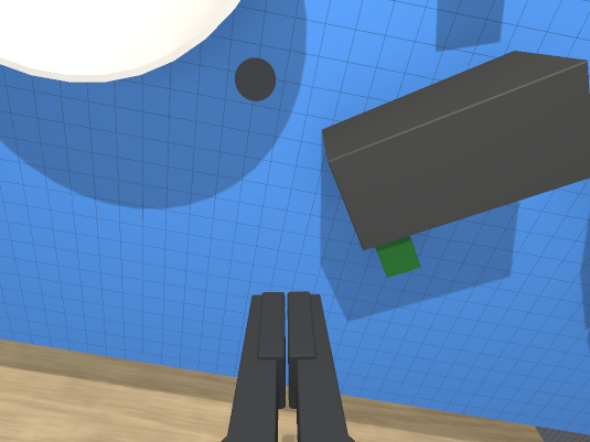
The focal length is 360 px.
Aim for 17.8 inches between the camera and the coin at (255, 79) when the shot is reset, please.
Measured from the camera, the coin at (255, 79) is 8.1 inches away.
